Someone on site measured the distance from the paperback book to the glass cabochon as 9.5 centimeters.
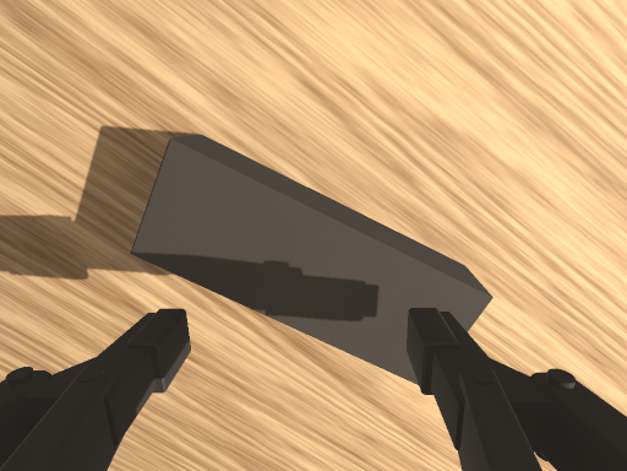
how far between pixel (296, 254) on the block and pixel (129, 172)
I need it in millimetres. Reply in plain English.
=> Between pixel (296, 254) on the block and pixel (129, 172), the distance is 75 millimetres.
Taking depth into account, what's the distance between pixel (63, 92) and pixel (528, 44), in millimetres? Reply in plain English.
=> The segment joining pixel (63, 92) and pixel (528, 44) has a length of 160 millimetres.
